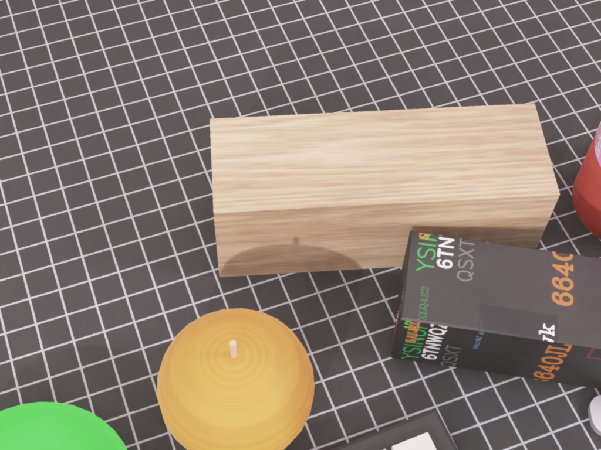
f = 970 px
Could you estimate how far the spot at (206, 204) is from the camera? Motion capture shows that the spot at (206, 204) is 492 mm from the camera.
492 mm
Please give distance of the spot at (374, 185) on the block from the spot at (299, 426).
112 mm
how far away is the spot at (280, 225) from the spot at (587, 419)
163 mm
